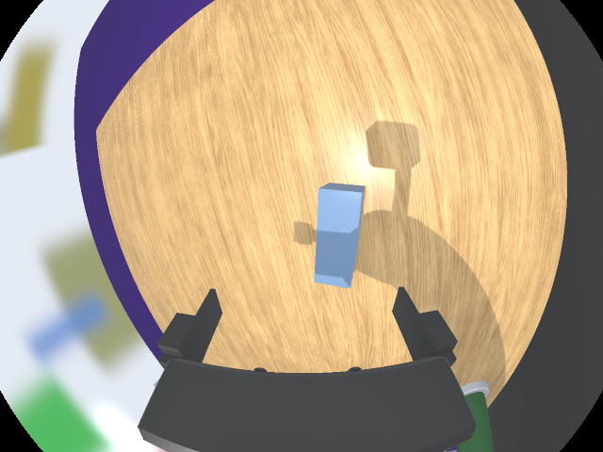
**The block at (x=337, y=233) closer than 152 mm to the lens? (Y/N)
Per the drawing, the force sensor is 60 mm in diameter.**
N

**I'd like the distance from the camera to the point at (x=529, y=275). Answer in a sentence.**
Along the camera's viewing axis, the point at (x=529, y=275) is 170 mm out.

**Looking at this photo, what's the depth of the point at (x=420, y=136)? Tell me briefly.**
The depth of the point at (x=420, y=136) is 186 mm.

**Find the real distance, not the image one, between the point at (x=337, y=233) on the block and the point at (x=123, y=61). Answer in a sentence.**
The 3D distance between the point at (x=337, y=233) on the block and the point at (x=123, y=61) comes to 2779 mm.

